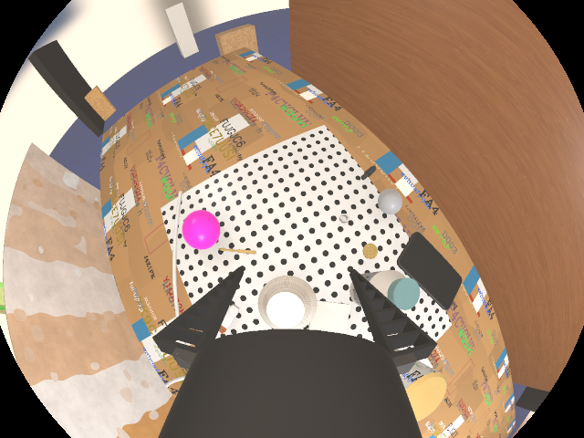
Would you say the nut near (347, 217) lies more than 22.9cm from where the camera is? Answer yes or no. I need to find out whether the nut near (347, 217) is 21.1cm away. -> yes
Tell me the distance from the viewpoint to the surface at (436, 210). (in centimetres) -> approx. 28.7cm
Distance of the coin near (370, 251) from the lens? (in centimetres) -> approx. 26.7cm
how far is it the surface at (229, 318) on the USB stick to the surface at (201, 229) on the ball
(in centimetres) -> approx. 12.8cm
